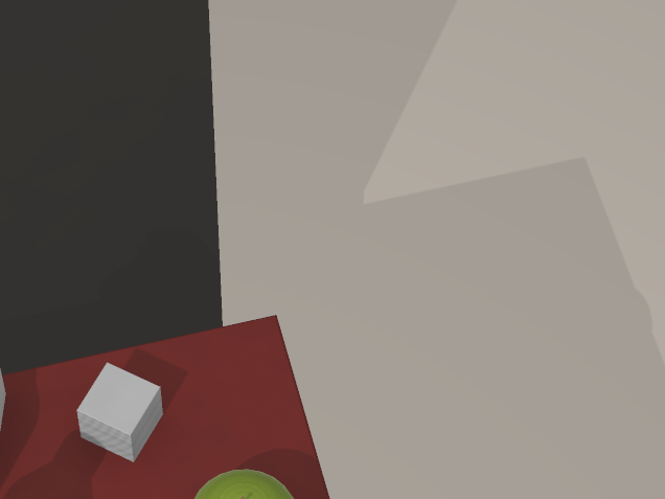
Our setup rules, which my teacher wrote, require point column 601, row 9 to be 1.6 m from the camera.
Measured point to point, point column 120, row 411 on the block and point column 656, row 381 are 1.1 m apart.
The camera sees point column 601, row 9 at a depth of 2.94 m.
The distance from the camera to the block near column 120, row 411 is 1.7 m.
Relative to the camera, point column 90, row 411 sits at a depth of 1.7 m.
